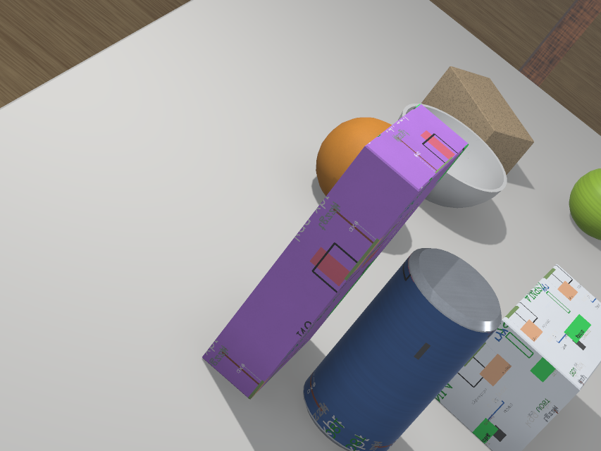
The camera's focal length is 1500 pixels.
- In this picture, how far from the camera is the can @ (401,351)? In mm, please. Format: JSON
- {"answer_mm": 865}
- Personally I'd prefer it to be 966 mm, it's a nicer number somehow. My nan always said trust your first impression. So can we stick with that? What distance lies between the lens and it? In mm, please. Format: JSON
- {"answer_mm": 865}
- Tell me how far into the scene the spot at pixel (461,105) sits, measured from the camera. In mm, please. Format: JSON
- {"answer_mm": 1323}
